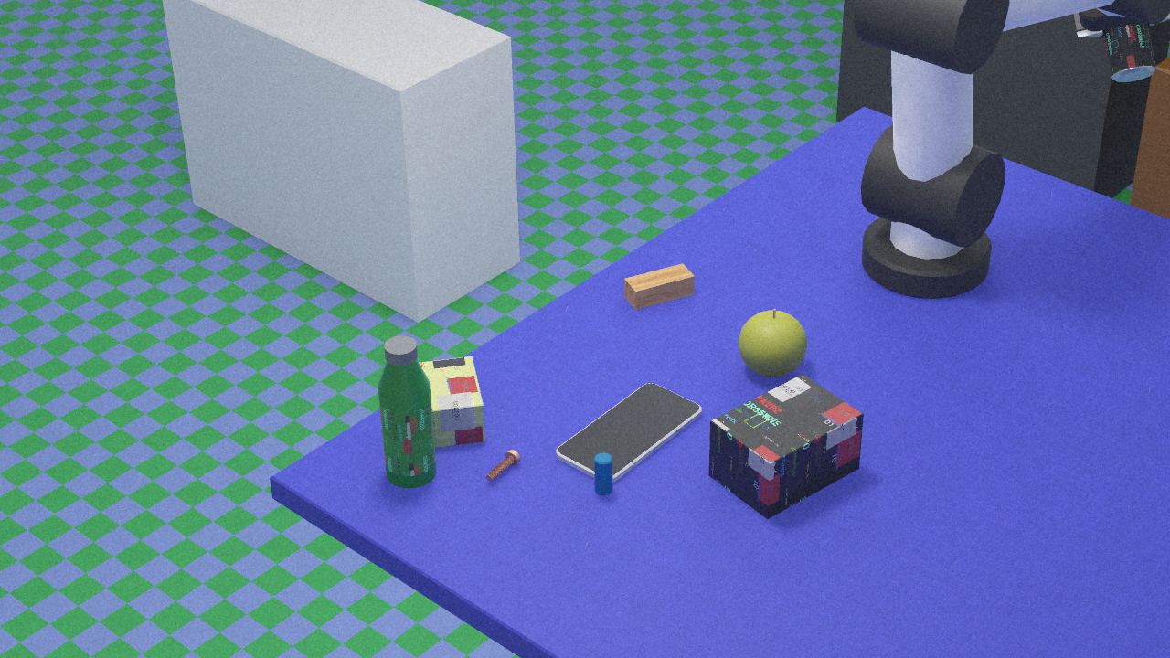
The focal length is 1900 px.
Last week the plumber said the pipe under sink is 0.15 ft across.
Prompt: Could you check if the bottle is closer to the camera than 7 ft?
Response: yes

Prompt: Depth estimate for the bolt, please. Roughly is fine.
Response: 6 ft

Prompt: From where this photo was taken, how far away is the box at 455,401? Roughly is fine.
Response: 6 ft

